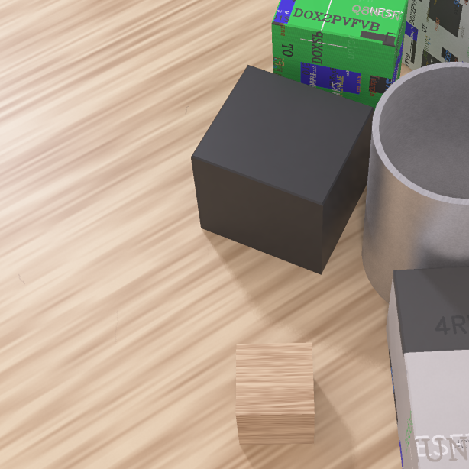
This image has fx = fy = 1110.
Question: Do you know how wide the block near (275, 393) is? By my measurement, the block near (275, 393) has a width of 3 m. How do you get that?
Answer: 3 m can't be right, so I'll go by the picture.
Distance ≈ 49.8 cm
Edges: (236, 393), (313, 393)
Size in pixels = 313 - 236 = 77 px
Real size = distance * size in pixels / focal length = 49.8 * 77 / 1110 = 3.5 cm
